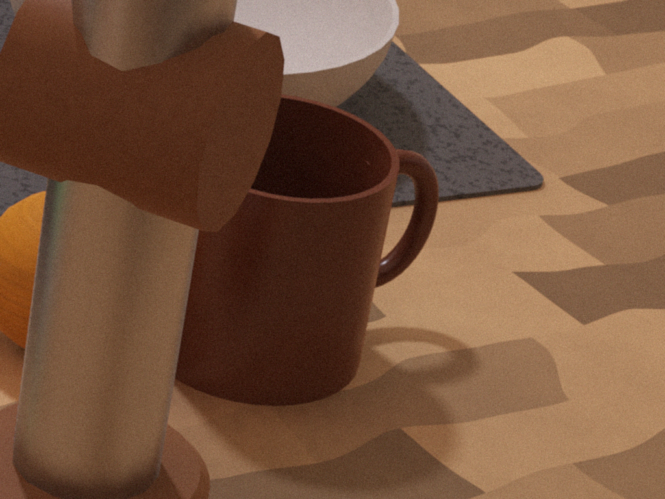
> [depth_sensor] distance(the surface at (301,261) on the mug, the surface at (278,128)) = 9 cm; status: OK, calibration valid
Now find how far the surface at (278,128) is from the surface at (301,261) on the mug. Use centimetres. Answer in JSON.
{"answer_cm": 9}
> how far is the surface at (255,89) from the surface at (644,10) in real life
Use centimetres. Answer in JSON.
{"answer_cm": 66}
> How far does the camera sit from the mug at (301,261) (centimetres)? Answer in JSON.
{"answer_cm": 102}
